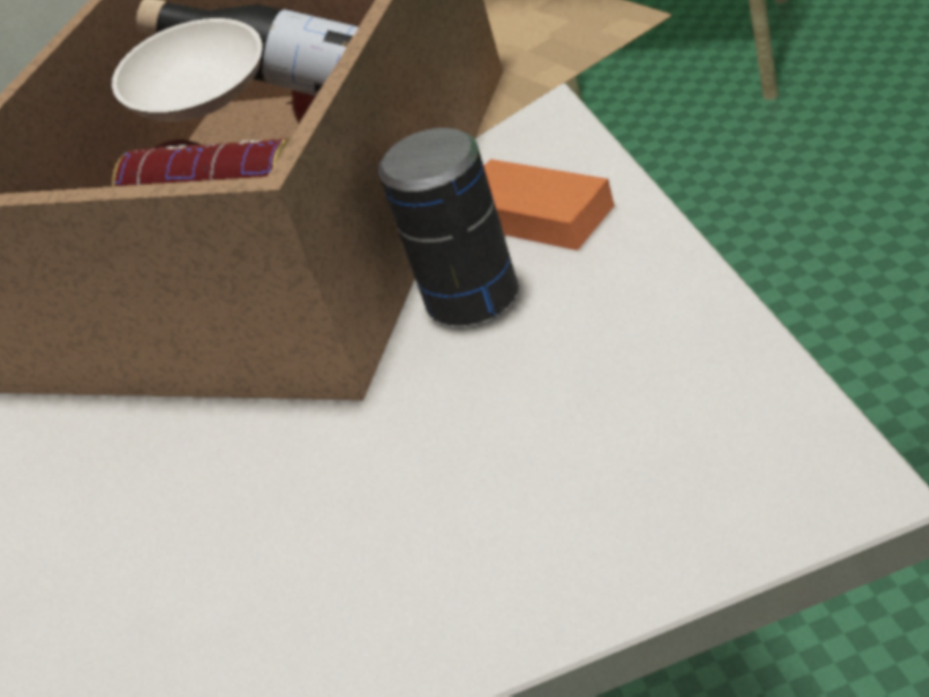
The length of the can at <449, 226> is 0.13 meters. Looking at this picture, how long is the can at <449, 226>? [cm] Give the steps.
Physical span ~ 13.0 cm (given)
So the length is 13.0 cm.
